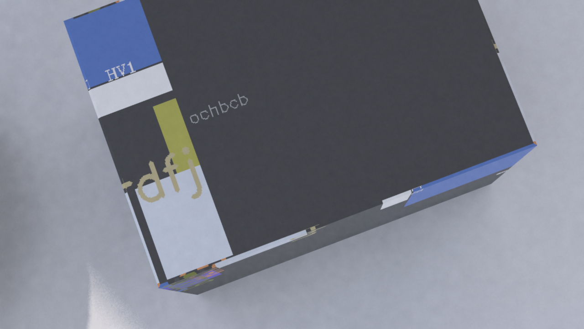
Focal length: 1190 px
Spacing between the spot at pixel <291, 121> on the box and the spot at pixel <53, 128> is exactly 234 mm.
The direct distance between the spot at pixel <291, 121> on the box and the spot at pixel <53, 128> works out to 234 mm.
